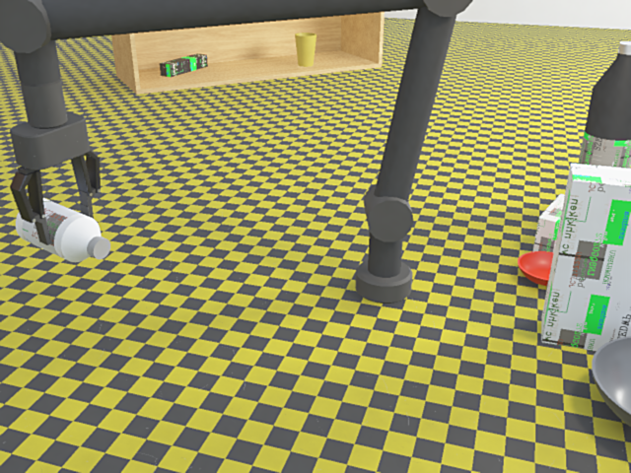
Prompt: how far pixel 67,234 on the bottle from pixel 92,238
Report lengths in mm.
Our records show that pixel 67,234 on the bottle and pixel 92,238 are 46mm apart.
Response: 46mm

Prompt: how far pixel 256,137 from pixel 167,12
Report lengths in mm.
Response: 1223mm

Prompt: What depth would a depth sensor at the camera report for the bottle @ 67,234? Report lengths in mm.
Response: 1242mm

